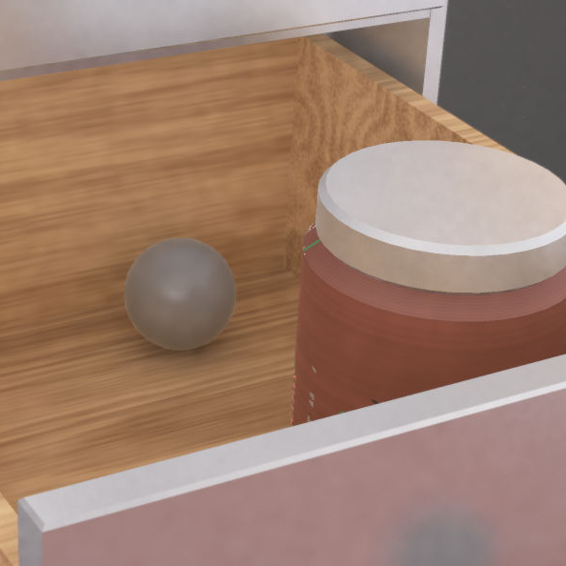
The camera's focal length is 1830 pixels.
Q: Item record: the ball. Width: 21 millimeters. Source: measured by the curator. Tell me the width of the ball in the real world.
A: 21 millimeters
